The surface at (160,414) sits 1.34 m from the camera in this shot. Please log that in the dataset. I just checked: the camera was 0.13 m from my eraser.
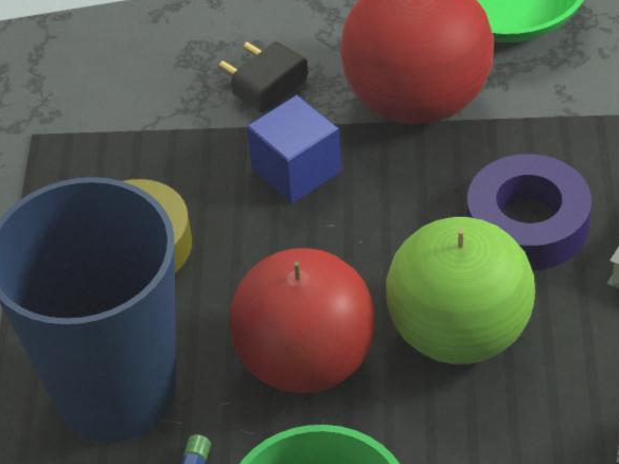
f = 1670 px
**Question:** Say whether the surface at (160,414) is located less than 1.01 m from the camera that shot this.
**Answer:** No.

